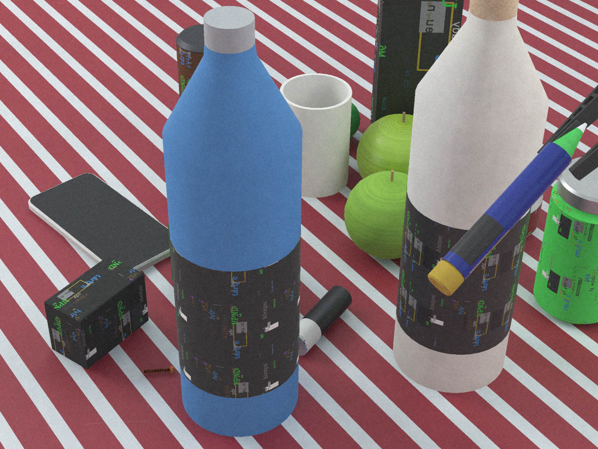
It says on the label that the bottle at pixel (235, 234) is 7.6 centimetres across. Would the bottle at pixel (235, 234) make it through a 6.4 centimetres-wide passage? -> No.
